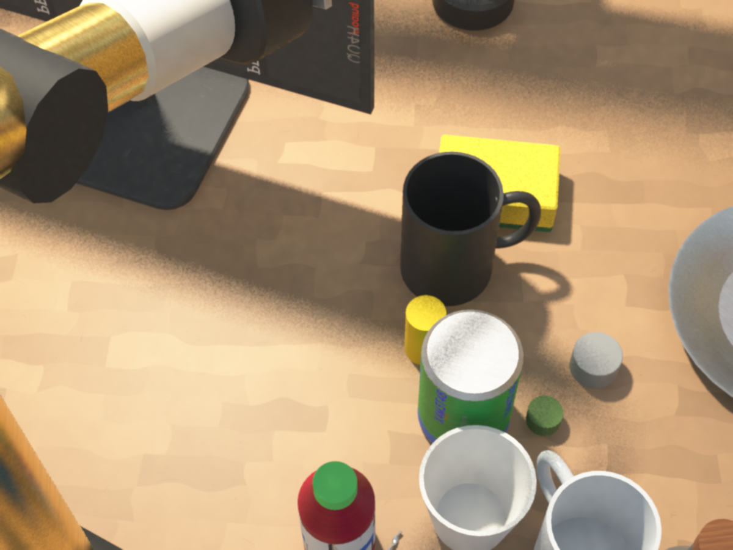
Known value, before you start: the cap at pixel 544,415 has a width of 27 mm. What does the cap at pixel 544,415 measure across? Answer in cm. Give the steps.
Real span = 2.7 cm, as given
No estimate is needed, so the answer is 2.7 cm.
